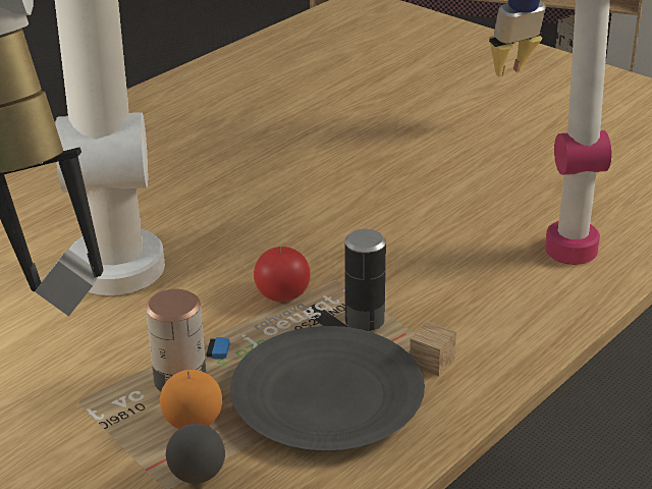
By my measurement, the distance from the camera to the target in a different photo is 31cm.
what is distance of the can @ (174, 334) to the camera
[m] Looks like 1.47 m.
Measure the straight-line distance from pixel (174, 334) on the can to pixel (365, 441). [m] Around 0.26 m.
